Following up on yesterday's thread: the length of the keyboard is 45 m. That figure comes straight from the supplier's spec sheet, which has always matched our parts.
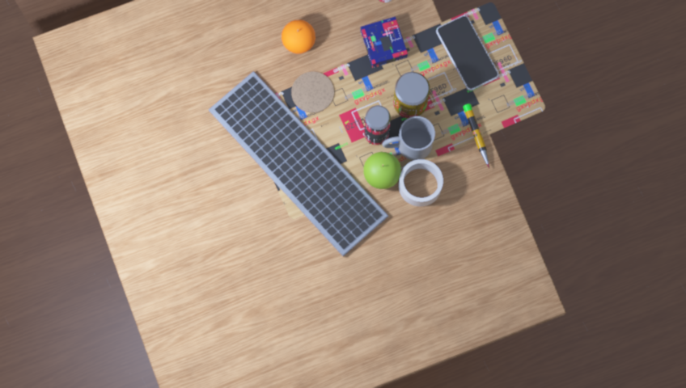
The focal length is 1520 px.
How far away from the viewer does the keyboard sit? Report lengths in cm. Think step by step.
45 m can't be right, so I'll go by the picture.
Physical size ≈ 43.2 cm
Opposite edges: (231, 90), (365, 236)
Size in pixels = √((365 - 231)² + (236 - 90)²) = 198 px
Distance = focal length · physical size / size in pixels = 1520 · 43.2 / 198 = 331.6 cm
